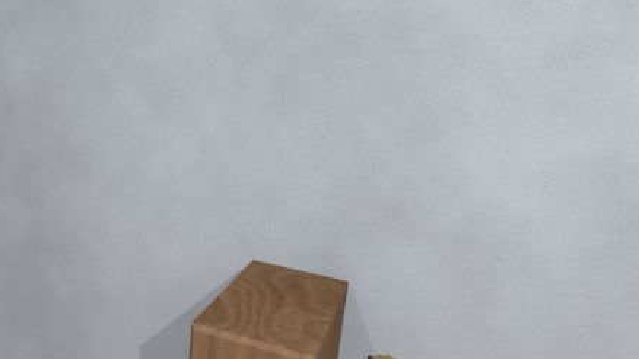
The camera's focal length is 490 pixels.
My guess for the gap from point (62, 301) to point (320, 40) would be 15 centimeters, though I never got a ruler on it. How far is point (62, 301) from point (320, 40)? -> 15.5 centimeters
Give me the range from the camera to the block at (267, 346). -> 12.6 centimeters
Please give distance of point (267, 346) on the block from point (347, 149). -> 6.8 centimeters
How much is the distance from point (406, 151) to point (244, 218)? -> 6.2 centimeters
